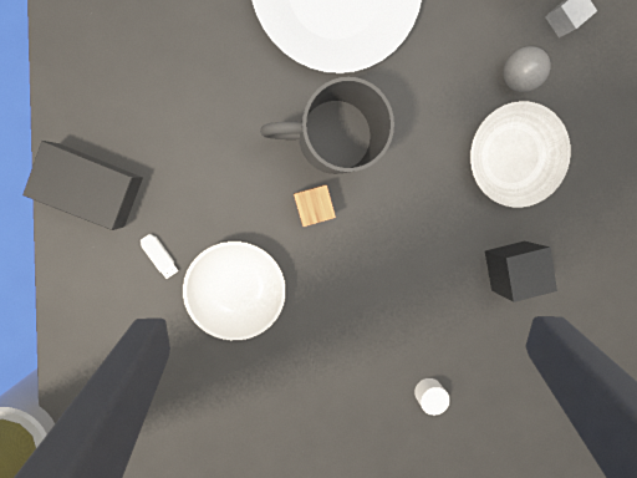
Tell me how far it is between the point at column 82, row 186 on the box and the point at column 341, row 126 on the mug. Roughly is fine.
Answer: 26cm.
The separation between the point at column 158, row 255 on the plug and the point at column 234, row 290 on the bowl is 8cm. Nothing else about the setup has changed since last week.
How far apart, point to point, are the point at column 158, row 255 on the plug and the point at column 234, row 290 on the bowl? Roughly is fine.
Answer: 8cm.
